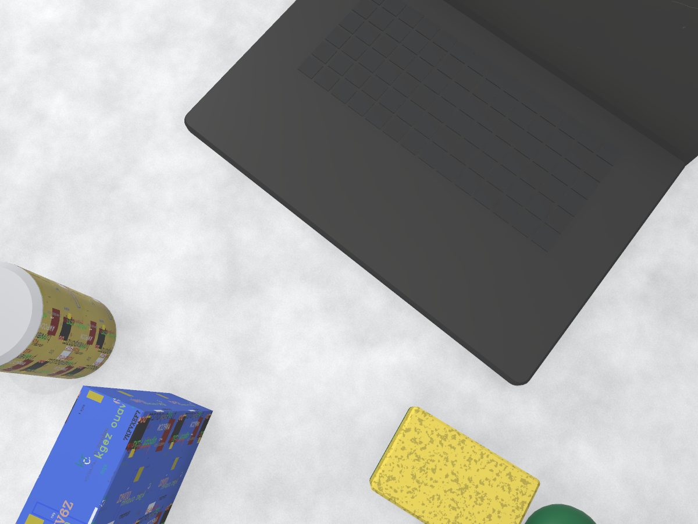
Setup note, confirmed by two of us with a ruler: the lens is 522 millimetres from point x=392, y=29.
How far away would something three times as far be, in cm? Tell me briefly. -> That comes to 156.6 centimeters.
